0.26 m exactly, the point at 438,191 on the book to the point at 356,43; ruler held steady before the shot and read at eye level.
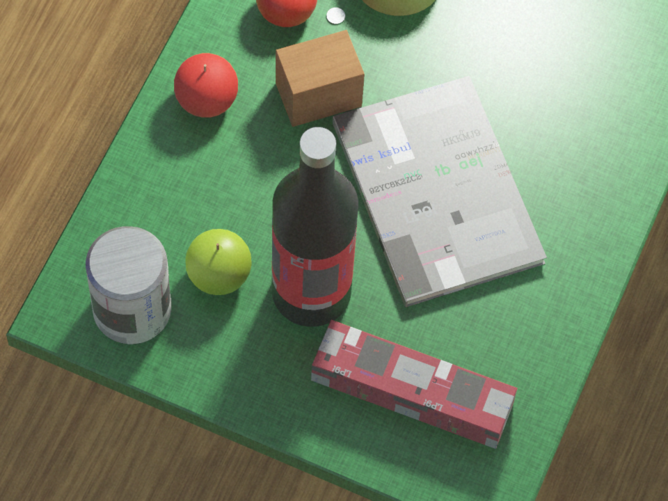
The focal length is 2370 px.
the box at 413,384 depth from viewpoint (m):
2.99
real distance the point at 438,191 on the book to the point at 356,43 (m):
0.26
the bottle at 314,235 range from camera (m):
2.84
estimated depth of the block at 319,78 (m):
3.14
